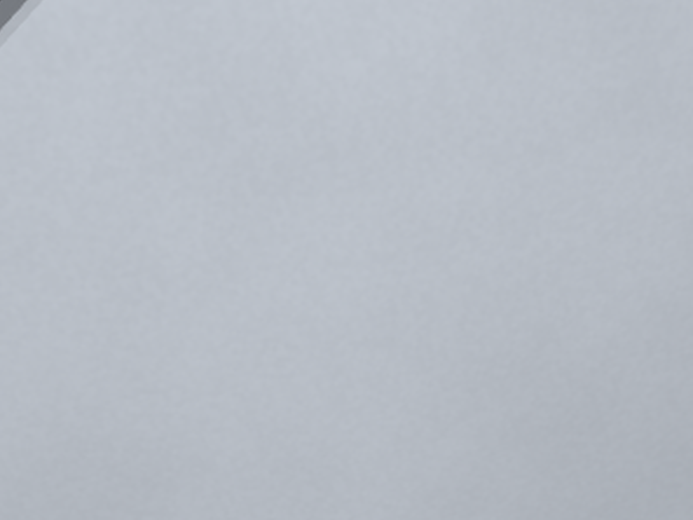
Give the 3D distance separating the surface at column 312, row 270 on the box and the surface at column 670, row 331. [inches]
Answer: 1.4 inches
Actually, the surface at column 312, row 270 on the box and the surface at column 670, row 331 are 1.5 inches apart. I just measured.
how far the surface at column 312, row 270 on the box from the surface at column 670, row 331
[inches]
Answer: 1.5 inches
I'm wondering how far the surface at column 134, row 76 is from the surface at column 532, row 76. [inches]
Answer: 1.4 inches
